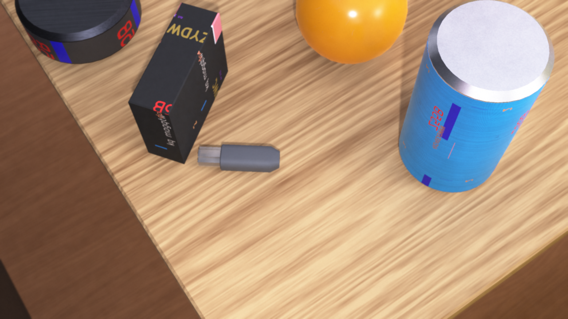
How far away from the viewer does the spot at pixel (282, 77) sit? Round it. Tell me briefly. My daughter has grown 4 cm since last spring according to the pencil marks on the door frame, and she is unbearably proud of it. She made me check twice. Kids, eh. 50 cm or so.
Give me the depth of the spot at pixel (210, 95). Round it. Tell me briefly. I'd say 48 cm.
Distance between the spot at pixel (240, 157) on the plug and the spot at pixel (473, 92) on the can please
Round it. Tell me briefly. I'd say 17 cm.
